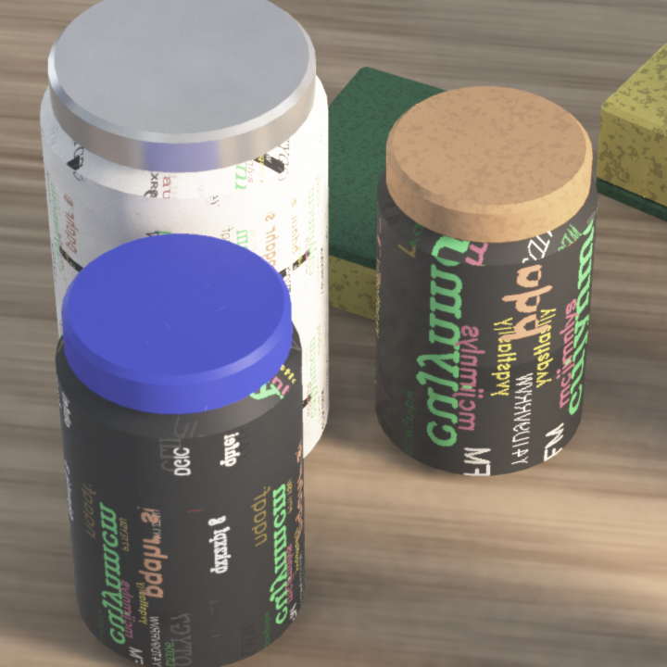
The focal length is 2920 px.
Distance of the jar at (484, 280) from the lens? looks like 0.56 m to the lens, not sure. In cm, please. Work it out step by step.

True size: about 6.9 cm
Endpoints: (376, 279), (591, 283)
Apparent size = sqrt((591 - 376)^2 + (283 - 279)^2) = 215 px
Depth = focal length * true size / apparent size = 2920 * 6.9 / 215 = 93.7 cm
